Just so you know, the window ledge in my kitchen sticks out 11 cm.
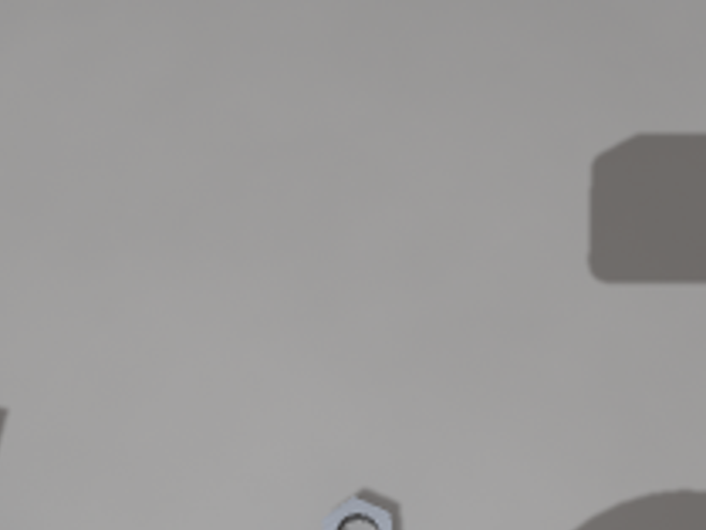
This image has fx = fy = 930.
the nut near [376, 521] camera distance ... 21.1 cm
